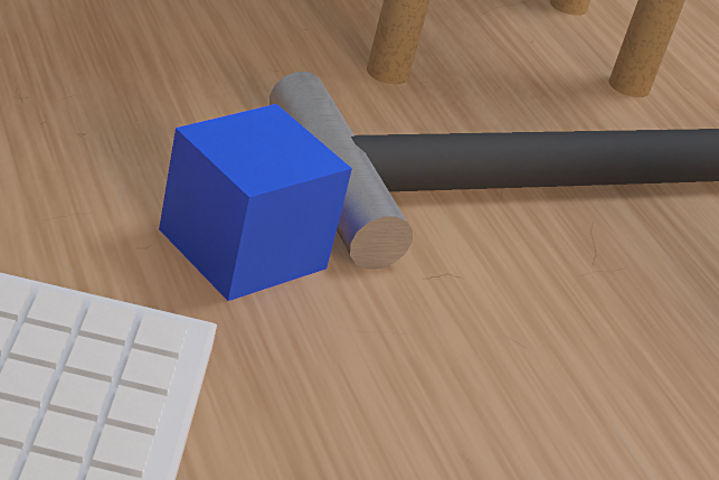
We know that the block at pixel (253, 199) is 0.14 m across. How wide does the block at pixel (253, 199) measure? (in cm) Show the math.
Real size = 14.0 cm (your figure)
Answer: 14.0 cm
